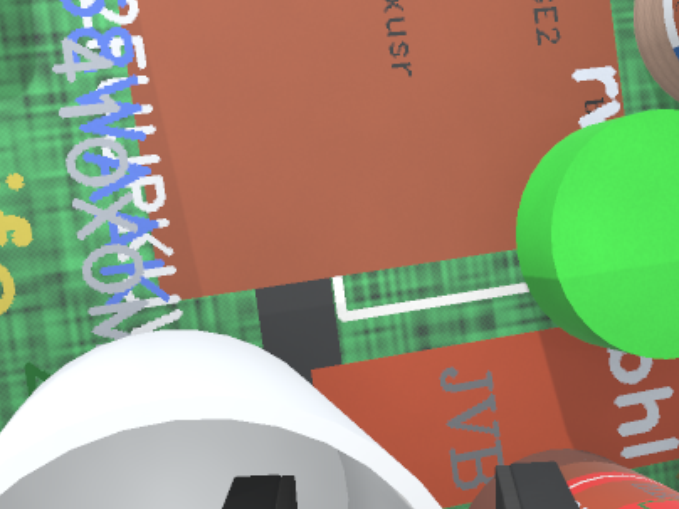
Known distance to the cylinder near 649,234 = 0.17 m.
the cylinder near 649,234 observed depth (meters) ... 0.17
